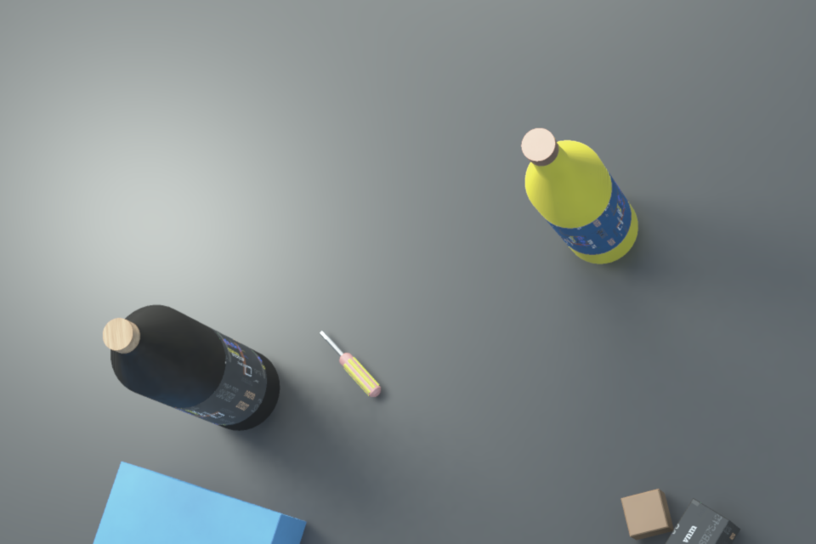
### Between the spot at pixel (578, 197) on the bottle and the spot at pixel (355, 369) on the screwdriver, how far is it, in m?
0.35m.

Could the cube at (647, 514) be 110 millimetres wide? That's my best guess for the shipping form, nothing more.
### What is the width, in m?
0.04m.

